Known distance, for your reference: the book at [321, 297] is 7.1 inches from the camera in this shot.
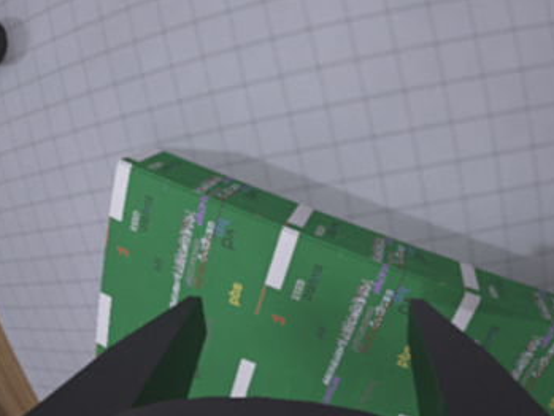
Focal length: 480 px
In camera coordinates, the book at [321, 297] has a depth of 7.1 inches.
